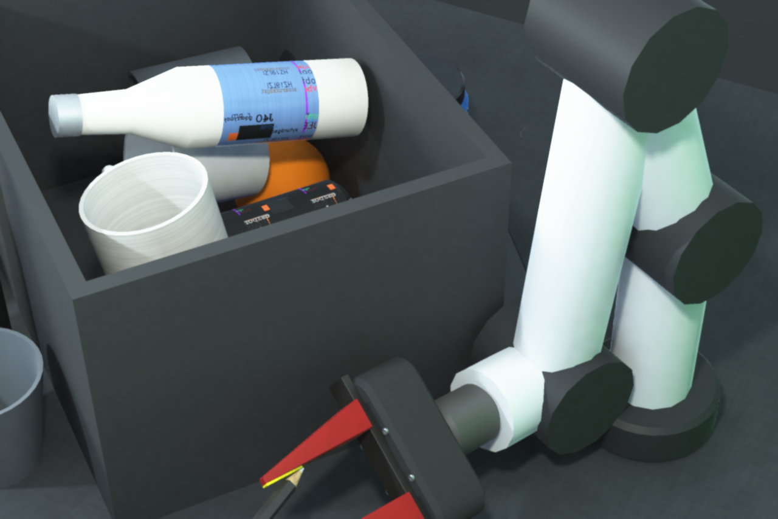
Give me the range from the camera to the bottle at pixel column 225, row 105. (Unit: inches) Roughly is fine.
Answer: 44 inches.
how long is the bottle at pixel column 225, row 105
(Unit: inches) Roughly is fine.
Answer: 9 inches.
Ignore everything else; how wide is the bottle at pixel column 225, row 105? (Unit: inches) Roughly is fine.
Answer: 2 inches.
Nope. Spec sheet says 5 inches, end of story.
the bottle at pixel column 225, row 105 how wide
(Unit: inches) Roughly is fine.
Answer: 5 inches.
